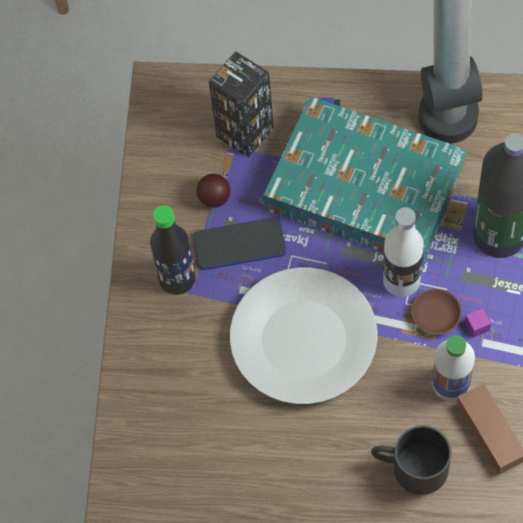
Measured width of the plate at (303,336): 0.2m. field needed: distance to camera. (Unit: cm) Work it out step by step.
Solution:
True size = 20.0 cm (from the question)
Edge pixels: (230, 335), (376, 335)
Apparent size = 376 - 230 = 146 px
Focal length: about 1780 px
Depth = focal length * true size / apparent size = 1780 * 20.0 / 146 = 243.8 cm
